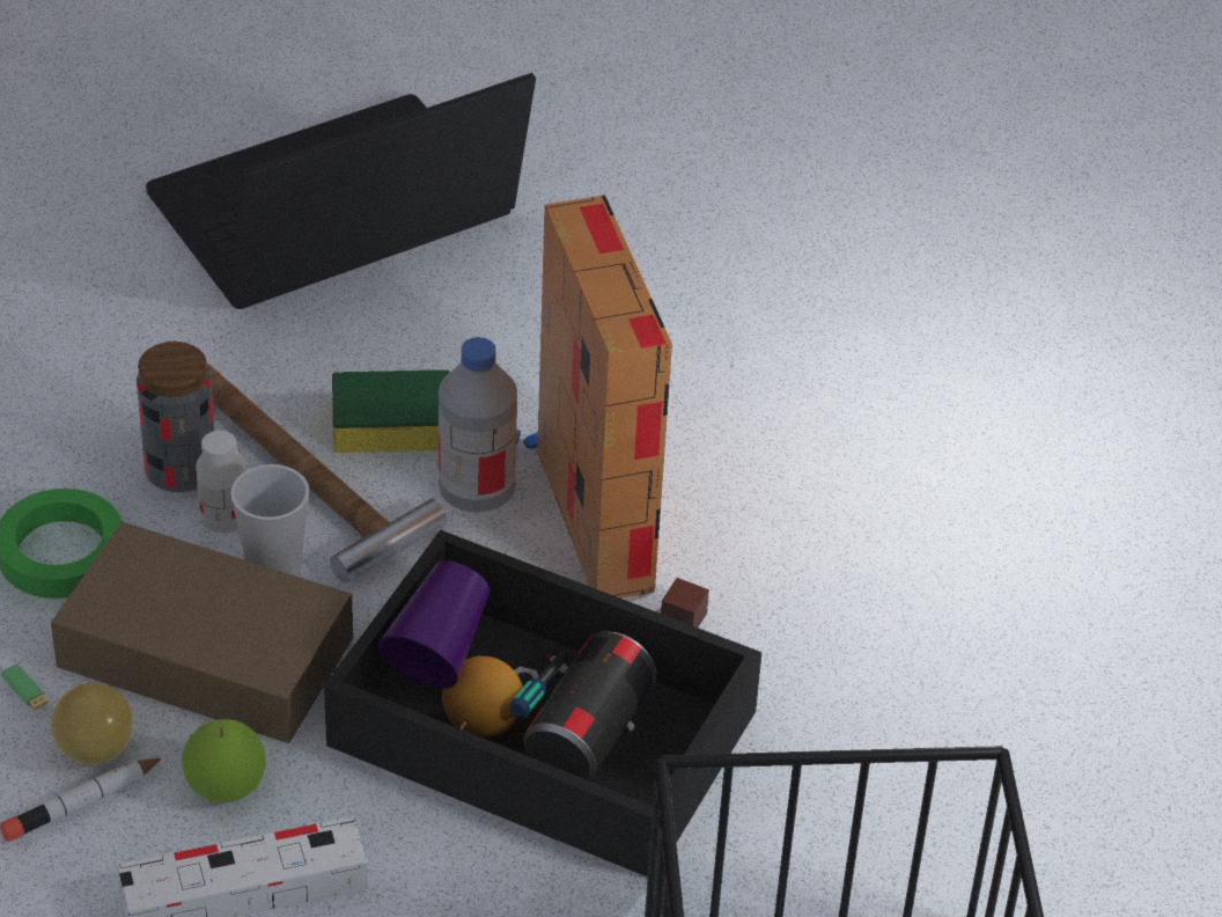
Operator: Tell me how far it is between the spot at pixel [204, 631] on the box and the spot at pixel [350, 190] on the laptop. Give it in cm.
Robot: 51
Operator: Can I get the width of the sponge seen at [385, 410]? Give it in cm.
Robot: 9
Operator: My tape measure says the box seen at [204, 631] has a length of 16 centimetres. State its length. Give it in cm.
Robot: 16
